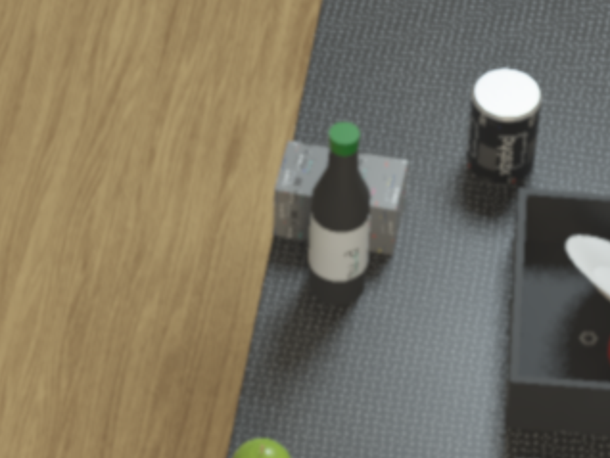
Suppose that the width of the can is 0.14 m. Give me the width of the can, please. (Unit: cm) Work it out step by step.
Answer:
Actual size = 14.0 cm (given)
Answer: 14.0 cm
